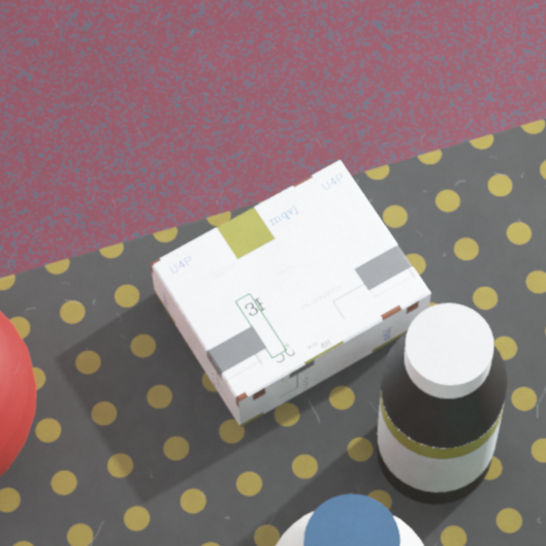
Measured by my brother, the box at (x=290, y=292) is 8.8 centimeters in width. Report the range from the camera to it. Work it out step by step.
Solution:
True span = 8.8 cm (from the question)
Edges: (191, 347), (390, 234)
Span in the image = √((390 − 191)² + (347 − 234)²) = 229 px
Focal length ≈ 2370 px
Distance from the camera = focal length × true span ÷ span in the image = 2370 × 8.8 ÷ 229 = 91.1 cm
